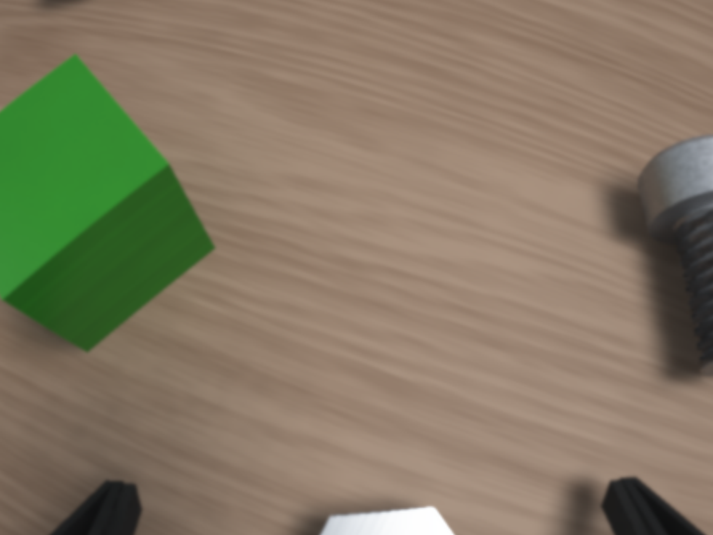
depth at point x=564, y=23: 16.8 centimeters
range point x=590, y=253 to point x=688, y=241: 2.4 centimeters
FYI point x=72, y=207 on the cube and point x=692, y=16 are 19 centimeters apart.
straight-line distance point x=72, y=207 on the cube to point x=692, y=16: 19 centimeters
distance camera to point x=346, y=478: 12.6 centimeters
